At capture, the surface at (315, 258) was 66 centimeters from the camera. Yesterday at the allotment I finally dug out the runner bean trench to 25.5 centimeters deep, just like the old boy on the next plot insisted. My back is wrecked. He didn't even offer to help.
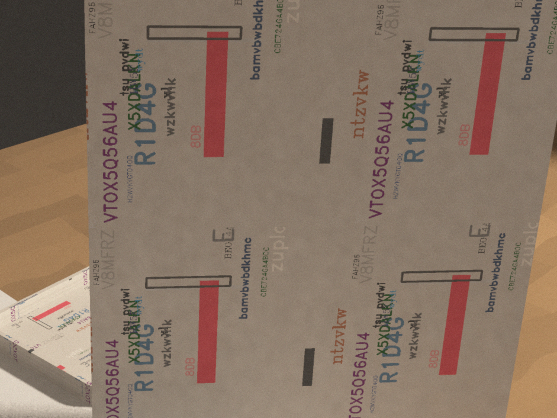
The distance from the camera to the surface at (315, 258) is 66 centimeters.
